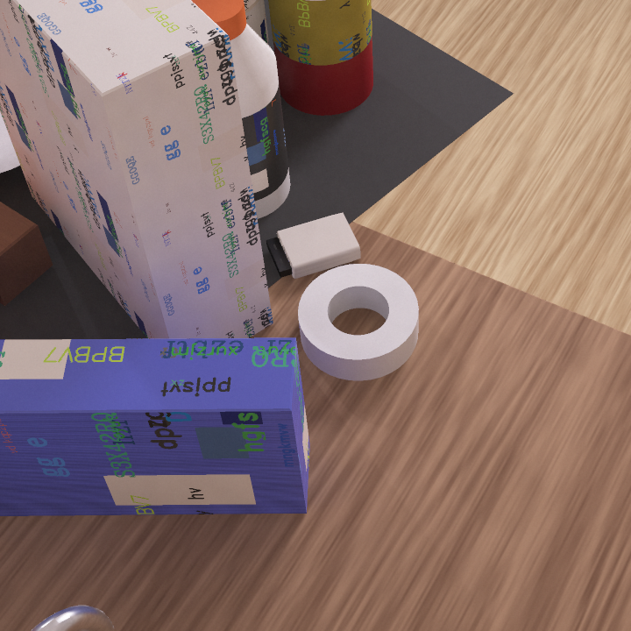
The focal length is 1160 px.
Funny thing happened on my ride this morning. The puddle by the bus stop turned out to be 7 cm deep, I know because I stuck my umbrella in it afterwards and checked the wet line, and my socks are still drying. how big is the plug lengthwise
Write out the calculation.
Depth ~ 63.9 cm
Edge pixels: (272, 259), (353, 234)
Apparent size = sqrt((353 - 272)**2 + (259 - 234)**2) = 85 px
Actual size = depth * apparent size / focal length = 63.9 * 85 / 1160 = 4.7 cm
